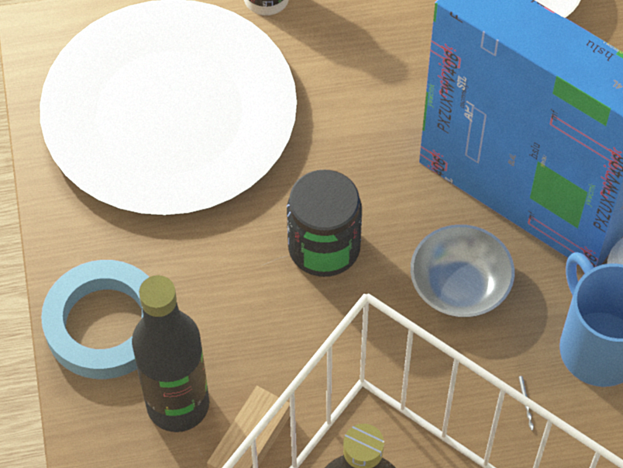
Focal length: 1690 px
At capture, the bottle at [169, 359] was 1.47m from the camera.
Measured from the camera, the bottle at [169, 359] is 1.47m away.
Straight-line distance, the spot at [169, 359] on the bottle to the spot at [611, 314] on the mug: 0.46m.
